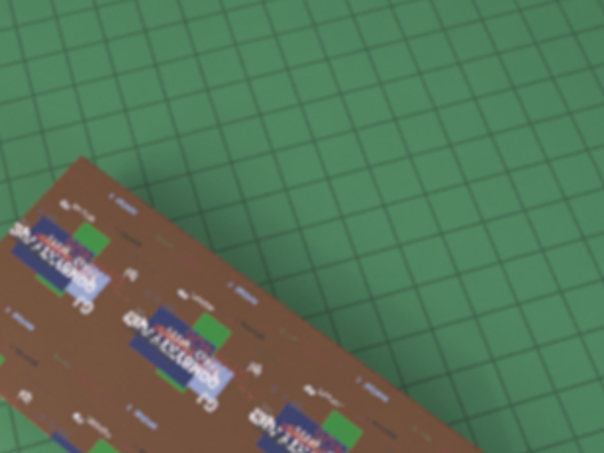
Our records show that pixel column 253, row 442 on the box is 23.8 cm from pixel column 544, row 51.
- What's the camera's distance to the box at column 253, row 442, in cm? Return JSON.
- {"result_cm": 32}
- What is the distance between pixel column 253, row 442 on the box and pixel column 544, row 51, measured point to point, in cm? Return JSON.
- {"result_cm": 23.8}
